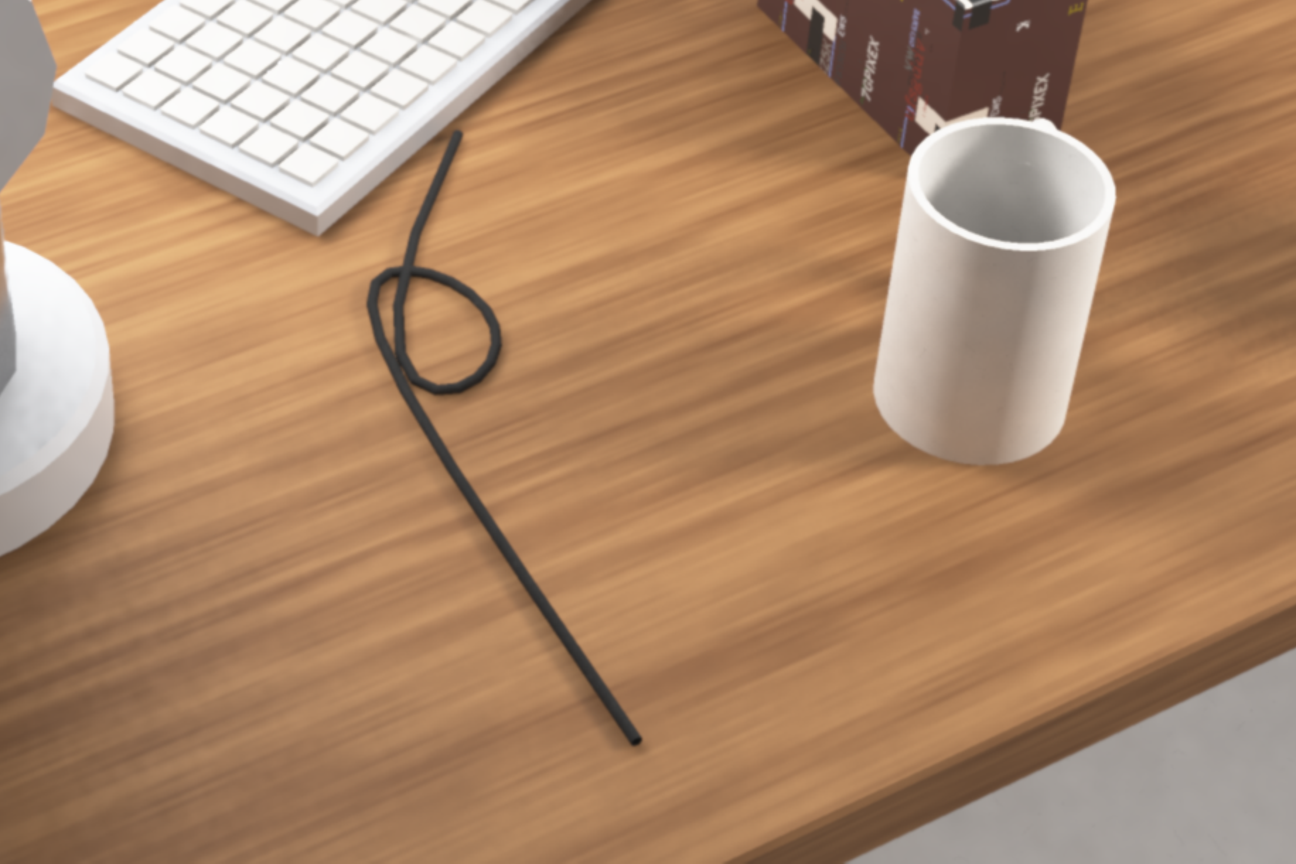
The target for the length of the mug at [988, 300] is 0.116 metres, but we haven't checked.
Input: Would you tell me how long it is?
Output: around 0.118 metres
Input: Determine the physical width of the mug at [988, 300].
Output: around 0.065 metres
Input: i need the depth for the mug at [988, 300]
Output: around 0.905 metres
